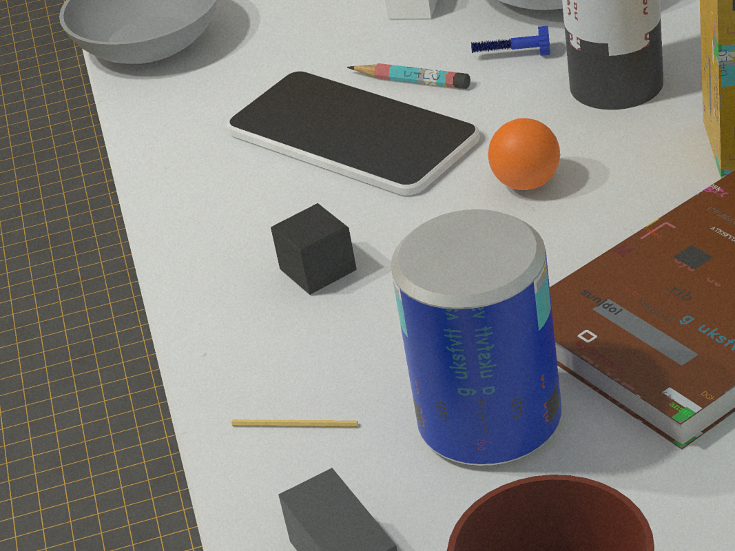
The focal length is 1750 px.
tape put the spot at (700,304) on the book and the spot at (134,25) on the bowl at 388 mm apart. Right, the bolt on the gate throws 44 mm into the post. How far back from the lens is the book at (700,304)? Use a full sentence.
The camera sees the book at (700,304) at a depth of 671 mm.
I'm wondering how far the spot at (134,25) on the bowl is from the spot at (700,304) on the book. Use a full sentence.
Taking depth into account, the spot at (700,304) on the book and the spot at (134,25) on the bowl are 388 mm apart.
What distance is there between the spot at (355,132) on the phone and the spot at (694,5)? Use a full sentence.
The straight-line distance between the spot at (355,132) on the phone and the spot at (694,5) is 191 mm.
